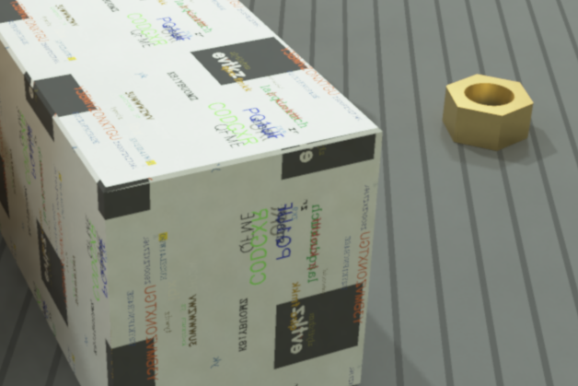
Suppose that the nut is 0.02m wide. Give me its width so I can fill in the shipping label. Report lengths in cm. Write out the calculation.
True span ≈ 2.0 cm (from the question)
Answer: 2.0 cm
